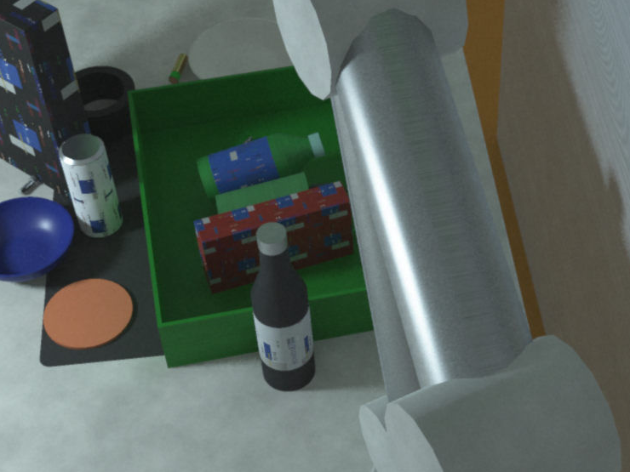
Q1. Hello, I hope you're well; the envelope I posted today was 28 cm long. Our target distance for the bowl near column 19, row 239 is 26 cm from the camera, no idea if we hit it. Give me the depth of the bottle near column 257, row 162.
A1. about 160 cm

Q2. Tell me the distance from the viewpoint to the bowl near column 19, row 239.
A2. about 164 cm

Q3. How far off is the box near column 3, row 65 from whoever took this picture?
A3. about 157 cm

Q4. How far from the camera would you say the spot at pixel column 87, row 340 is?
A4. about 152 cm

